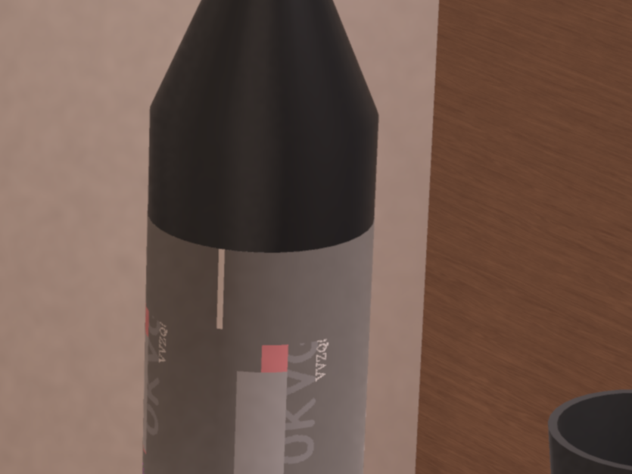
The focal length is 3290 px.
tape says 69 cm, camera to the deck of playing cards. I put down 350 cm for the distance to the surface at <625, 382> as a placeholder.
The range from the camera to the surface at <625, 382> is 453.4 cm.
